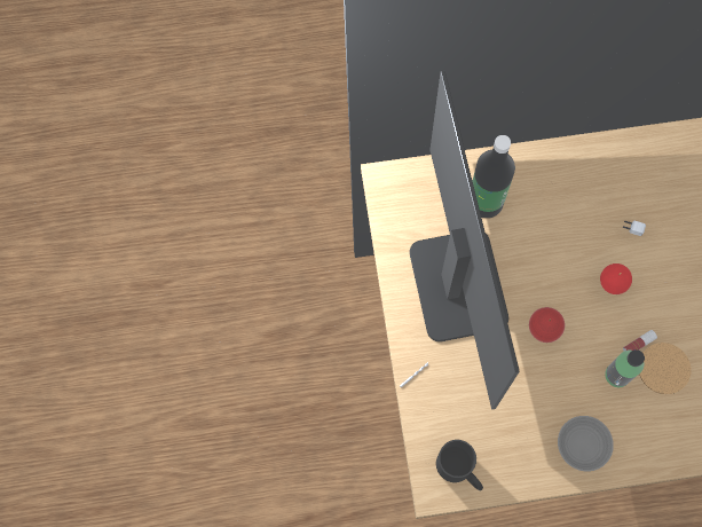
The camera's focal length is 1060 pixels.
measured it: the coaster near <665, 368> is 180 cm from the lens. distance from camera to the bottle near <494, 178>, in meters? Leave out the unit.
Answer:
1.73
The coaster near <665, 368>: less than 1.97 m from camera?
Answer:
yes
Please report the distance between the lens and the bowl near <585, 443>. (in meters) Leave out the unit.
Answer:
1.76
